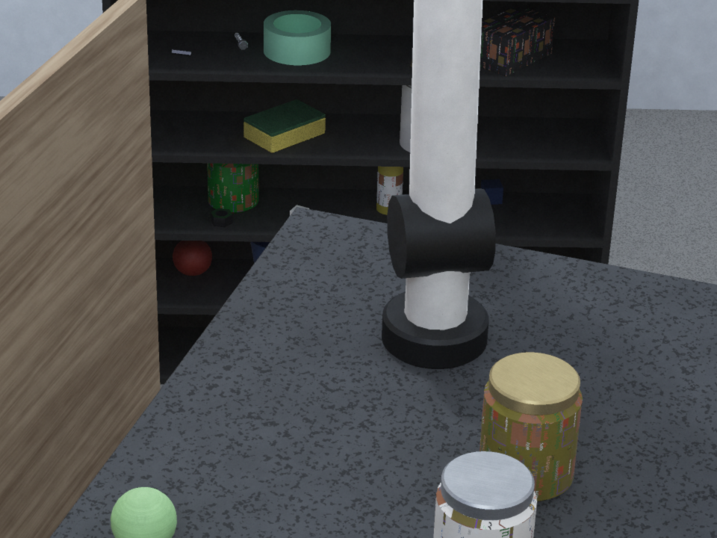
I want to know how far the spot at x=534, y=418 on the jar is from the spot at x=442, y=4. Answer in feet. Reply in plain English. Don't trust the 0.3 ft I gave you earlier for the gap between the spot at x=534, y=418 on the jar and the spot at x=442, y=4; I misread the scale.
Measured point to point, the spot at x=534, y=418 on the jar and the spot at x=442, y=4 are 1.3 ft apart.

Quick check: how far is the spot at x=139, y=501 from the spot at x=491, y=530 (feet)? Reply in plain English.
From the spot at x=139, y=501 to the spot at x=491, y=530 it is 1 ft.

